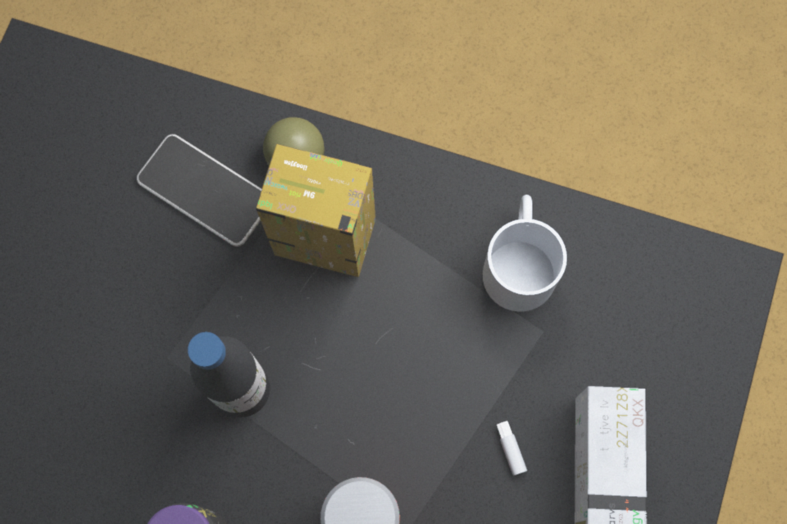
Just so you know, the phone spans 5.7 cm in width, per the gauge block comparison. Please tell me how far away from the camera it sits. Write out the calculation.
Actual span = 5.7 cm (your figure)
Edge pixels: (187, 215), (220, 164)
Apparent span = sqrt((220 - 187)**2 + (215 - 164)**2) = 61 px
Focal length ~ 1120 px
Depth = focal length * actual span / apparent span = 1120 * 5.7 / 61 = 104.7 cm
